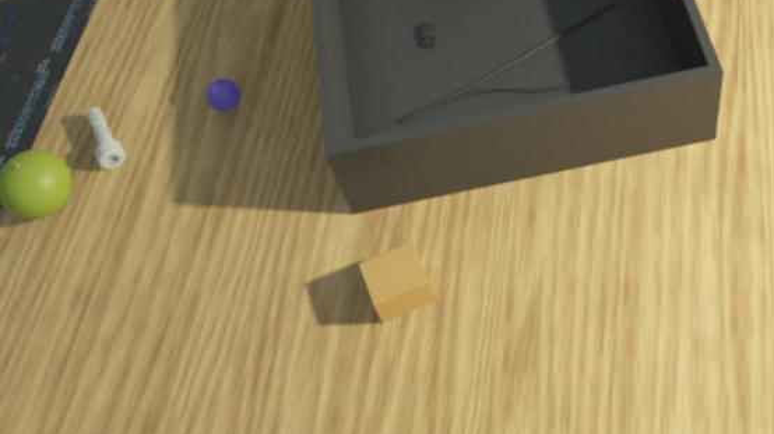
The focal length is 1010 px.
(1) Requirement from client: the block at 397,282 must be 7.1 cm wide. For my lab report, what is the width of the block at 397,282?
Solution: 5.6 cm
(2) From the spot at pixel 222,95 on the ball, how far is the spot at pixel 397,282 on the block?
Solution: 33.8 cm
